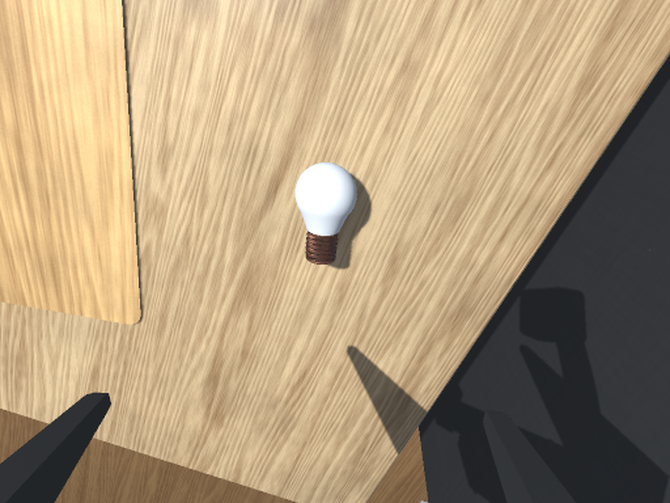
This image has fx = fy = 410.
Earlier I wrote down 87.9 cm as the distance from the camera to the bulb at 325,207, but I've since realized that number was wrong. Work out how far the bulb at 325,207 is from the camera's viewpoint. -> ~19.4 cm.
